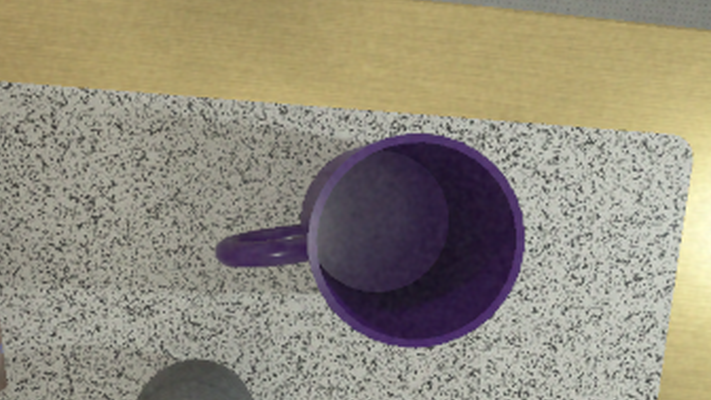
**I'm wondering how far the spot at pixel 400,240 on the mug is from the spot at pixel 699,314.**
6 inches

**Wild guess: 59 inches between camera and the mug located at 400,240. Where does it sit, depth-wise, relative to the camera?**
11 inches

